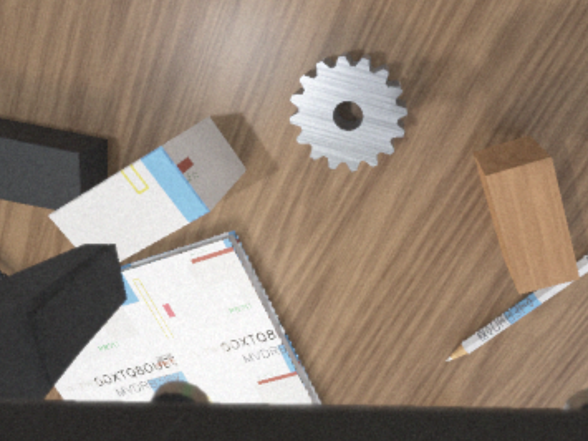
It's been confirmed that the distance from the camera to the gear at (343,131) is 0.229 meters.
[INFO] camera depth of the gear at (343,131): 0.229 meters
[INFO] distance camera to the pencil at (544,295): 0.261 meters
